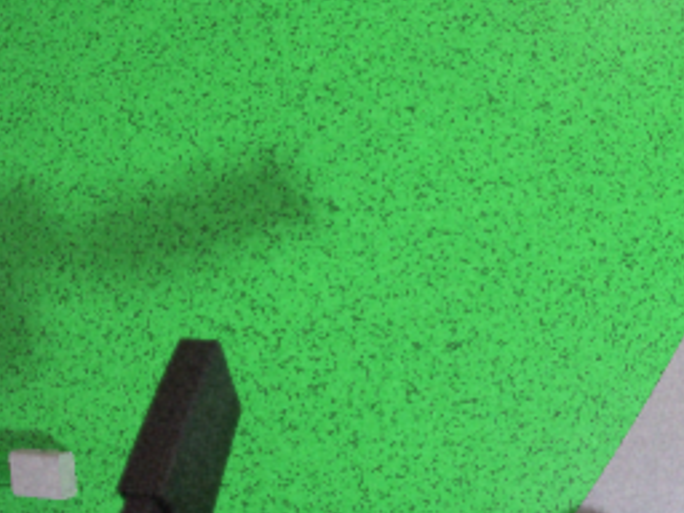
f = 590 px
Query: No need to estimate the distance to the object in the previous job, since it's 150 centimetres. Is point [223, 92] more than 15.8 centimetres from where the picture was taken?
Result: Yes.
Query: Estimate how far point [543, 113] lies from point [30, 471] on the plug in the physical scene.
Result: Roughly 22.8 centimetres.
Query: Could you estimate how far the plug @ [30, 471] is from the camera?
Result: Roughly 17.5 centimetres.
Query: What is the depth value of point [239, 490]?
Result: Roughly 18.6 centimetres.
